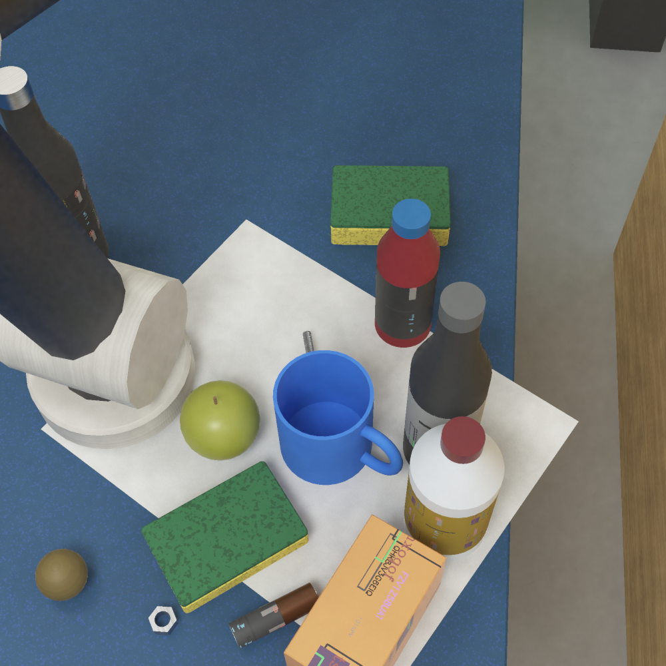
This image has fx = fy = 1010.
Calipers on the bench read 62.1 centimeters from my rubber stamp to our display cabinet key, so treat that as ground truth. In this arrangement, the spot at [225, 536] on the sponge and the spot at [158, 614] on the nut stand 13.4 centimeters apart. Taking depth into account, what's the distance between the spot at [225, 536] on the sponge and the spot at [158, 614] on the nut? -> 13.4 centimeters
